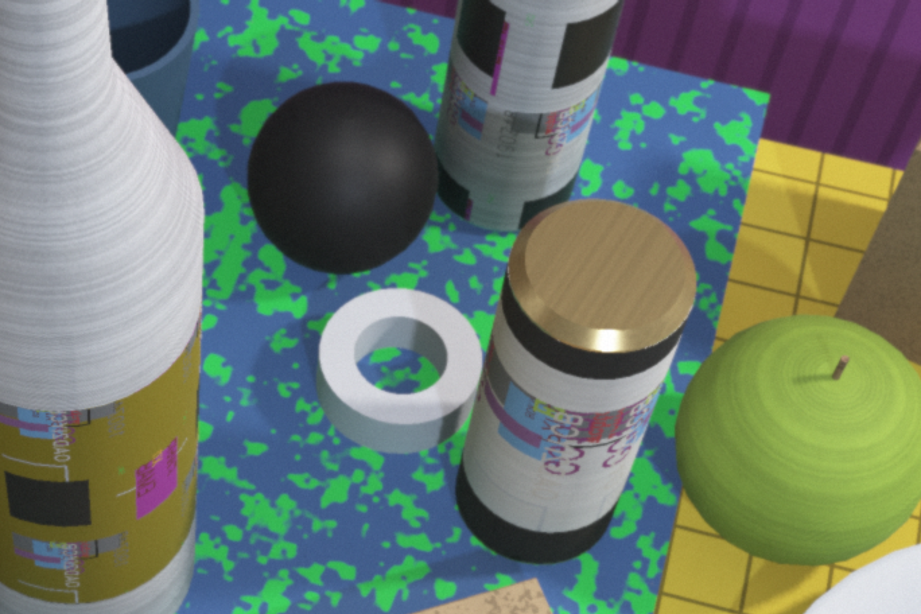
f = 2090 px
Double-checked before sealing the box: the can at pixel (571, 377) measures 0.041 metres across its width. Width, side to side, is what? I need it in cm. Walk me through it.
True size = 4.1 cm (your figure)
There's nothing to calculate: the width is 4.1 cm.
